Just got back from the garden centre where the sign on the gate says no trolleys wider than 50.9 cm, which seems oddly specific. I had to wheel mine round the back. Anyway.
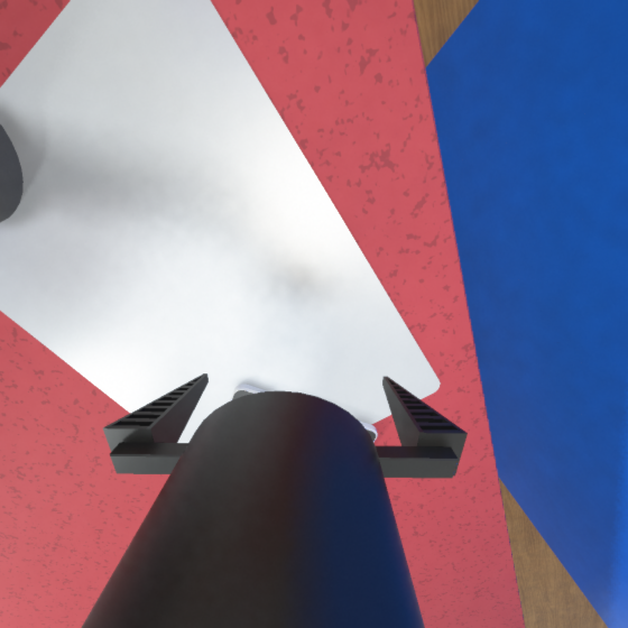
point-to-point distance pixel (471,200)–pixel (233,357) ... 74.5 cm.
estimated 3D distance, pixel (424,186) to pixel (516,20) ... 50.1 cm.
